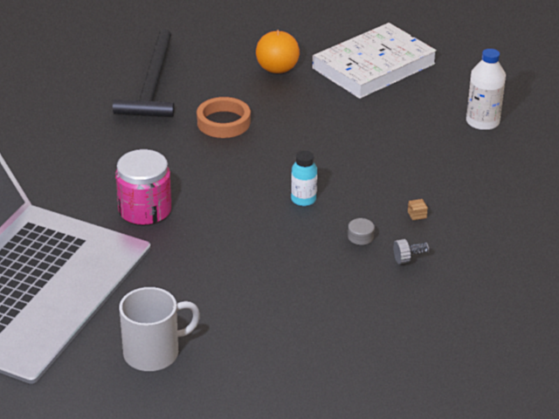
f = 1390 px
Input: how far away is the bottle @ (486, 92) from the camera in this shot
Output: Somewhere near 2.5 meters.
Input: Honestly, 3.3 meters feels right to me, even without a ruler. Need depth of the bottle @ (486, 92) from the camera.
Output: 2.5 meters.
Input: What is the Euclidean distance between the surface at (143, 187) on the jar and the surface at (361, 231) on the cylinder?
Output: Looks like 0.4 meters.
